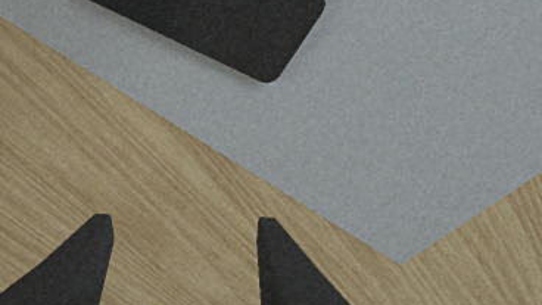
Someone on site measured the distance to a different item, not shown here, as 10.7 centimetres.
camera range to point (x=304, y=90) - 36.1 centimetres
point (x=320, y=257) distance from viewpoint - 48.2 centimetres
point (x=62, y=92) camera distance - 33.9 centimetres
